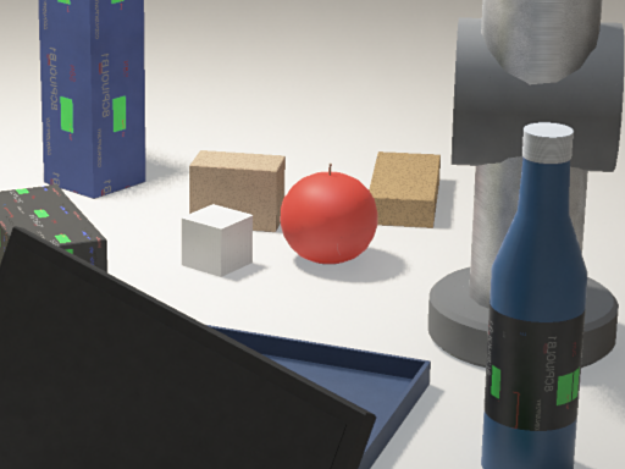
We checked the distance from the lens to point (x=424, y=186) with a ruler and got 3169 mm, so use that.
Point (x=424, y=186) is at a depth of 3169 mm.
